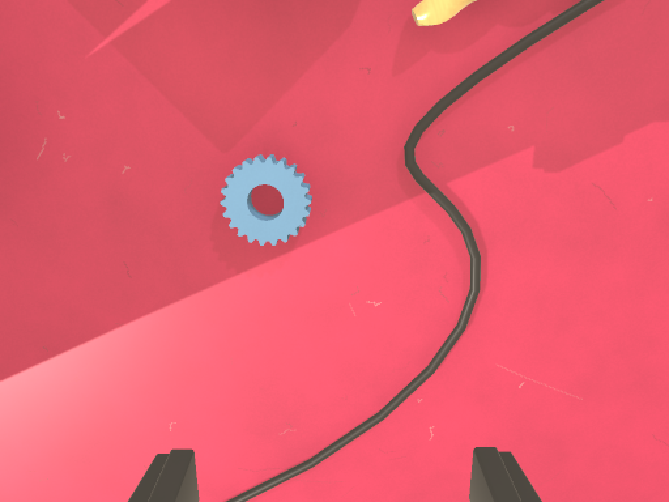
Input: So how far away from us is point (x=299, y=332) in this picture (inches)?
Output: 8.5
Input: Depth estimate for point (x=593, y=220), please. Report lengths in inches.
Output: 7.8
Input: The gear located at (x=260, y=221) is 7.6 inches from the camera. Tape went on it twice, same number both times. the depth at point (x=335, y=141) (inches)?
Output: 7.5
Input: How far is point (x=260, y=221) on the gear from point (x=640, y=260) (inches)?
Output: 5.9
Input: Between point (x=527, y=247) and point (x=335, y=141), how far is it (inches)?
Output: 3.4
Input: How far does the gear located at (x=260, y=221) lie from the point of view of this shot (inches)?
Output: 7.6
